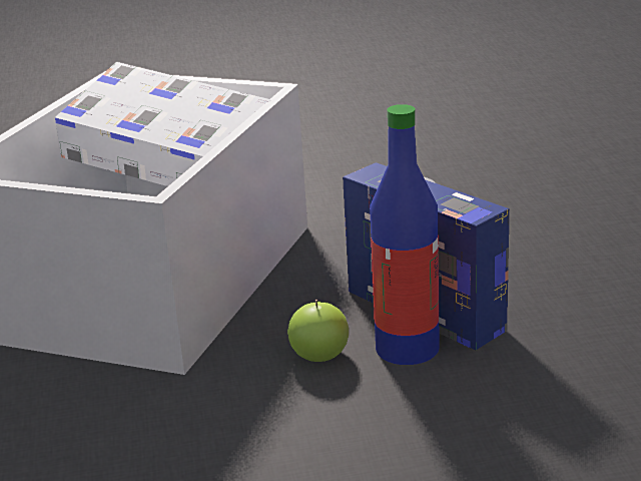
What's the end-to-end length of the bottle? Looks like 1 ft.
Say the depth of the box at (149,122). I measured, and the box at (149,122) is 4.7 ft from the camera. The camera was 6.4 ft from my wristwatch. Based on your figure, 4.7 ft.
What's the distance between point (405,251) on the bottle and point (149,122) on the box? 1.3 ft
